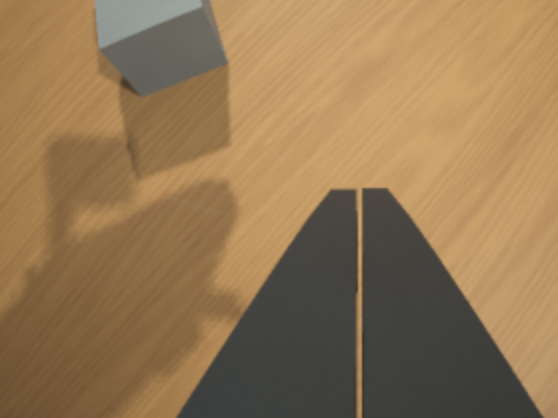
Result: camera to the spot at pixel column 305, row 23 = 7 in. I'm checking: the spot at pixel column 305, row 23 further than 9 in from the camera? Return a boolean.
False
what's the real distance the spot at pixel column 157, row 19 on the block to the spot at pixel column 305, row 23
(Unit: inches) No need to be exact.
3 in
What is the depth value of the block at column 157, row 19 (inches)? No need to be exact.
6 in
